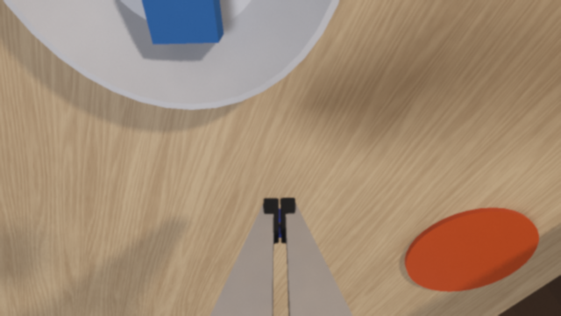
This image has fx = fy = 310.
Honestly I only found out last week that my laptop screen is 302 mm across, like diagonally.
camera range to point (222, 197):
219 mm.
